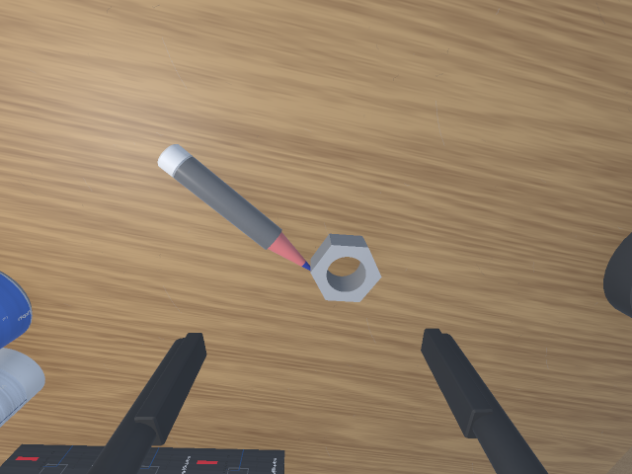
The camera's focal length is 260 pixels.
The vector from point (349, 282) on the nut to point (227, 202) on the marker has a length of 0.092 m.
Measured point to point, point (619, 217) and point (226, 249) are 0.262 m apart.
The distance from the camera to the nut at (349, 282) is 0.175 m.
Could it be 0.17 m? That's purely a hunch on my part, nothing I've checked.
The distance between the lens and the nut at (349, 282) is 0.175 m.
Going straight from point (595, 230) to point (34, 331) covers 0.41 m.
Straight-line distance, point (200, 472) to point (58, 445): 0.139 m.
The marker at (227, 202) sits 0.149 m from the camera.
